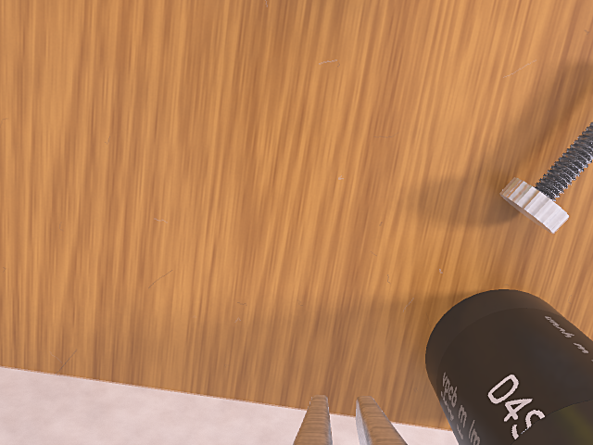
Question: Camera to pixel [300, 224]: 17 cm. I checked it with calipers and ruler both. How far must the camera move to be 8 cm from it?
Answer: That comes to 9 cm.

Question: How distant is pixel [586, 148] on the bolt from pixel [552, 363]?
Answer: It comes to 6.3 cm.

